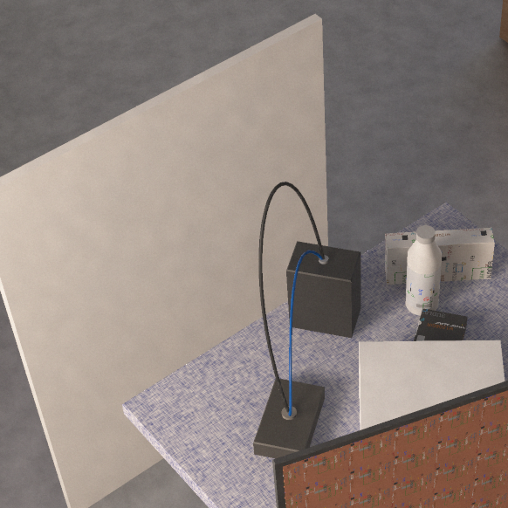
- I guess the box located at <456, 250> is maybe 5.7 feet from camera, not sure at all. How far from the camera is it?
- 7.3 feet
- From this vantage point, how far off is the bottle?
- 7.1 feet
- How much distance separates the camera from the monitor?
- 5.6 feet
